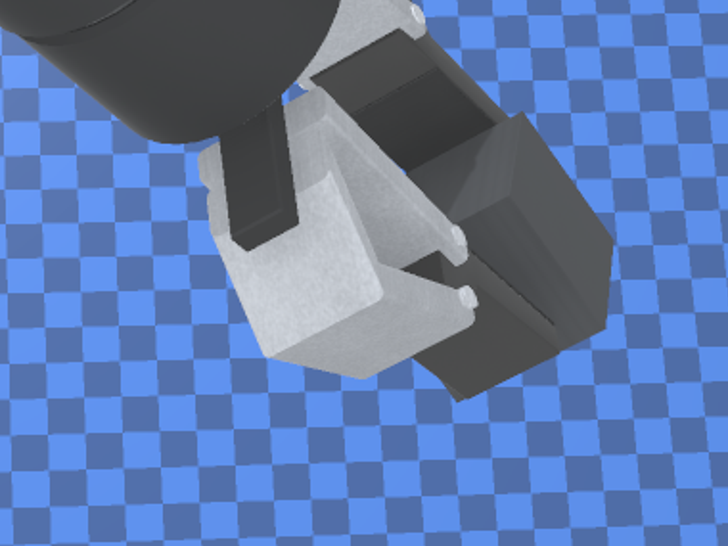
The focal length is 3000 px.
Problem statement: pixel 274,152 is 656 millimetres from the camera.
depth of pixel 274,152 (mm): 656
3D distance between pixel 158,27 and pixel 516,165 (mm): 135
